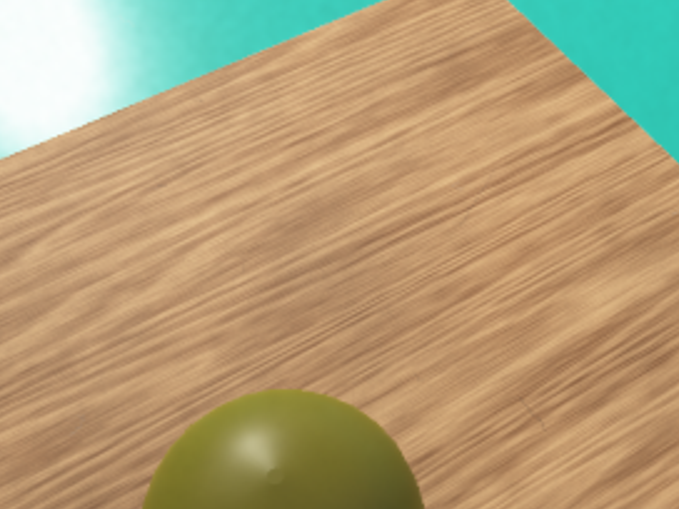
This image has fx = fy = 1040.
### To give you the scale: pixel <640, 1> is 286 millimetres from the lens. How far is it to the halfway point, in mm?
143 millimetres

